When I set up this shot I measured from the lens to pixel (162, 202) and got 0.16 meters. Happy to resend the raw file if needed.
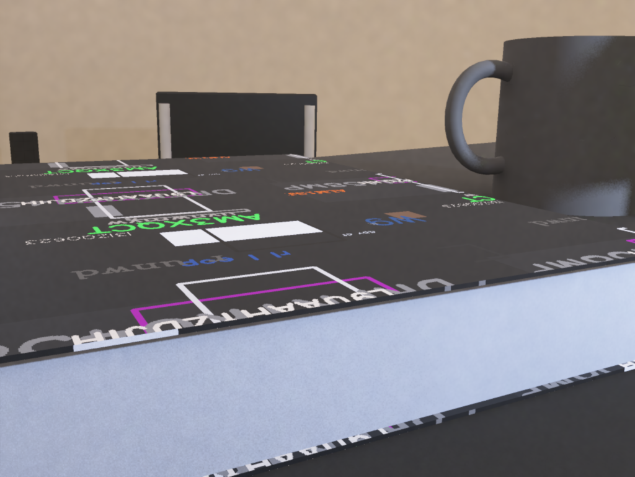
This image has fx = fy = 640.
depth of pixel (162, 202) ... 0.16 meters
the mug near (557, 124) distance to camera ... 0.27 meters
